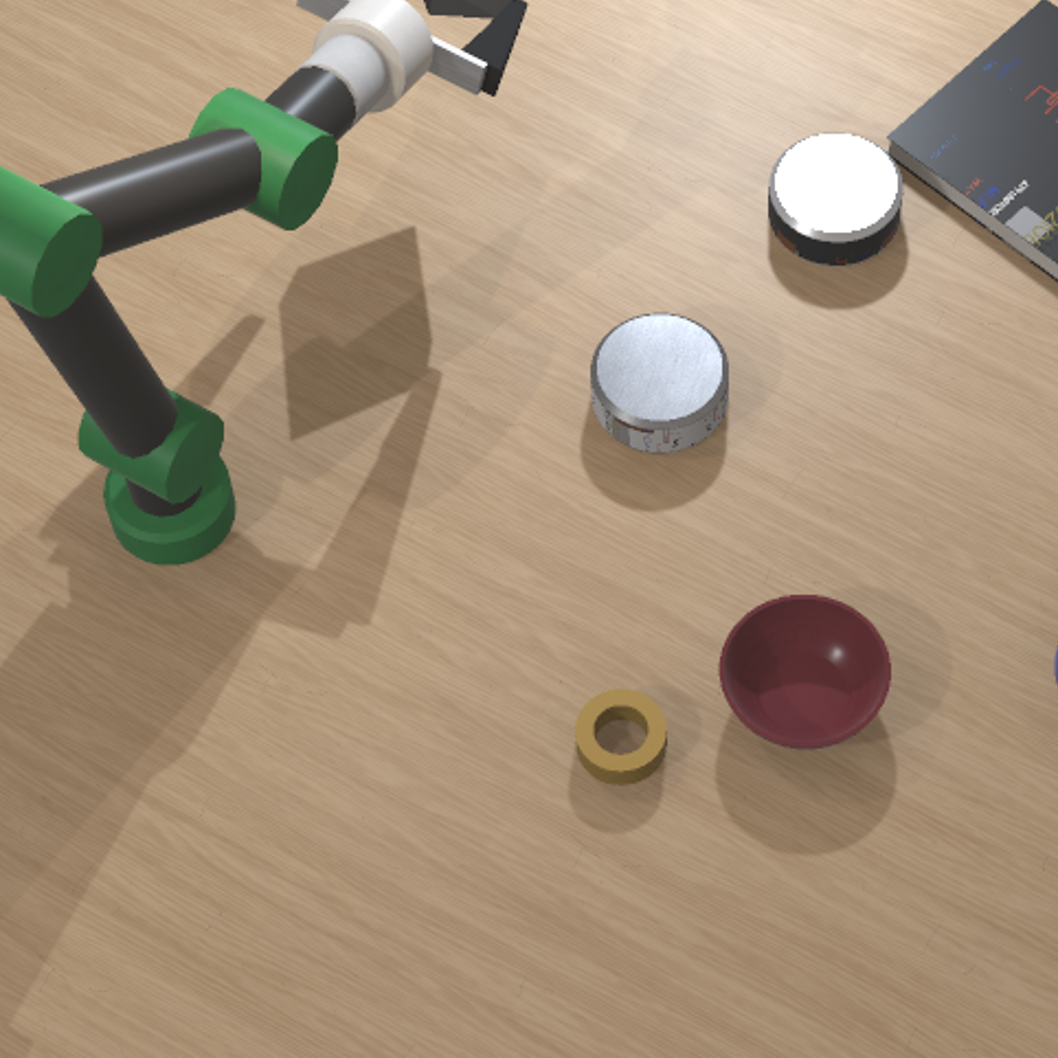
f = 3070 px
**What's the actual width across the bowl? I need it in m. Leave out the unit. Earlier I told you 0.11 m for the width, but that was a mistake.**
0.1

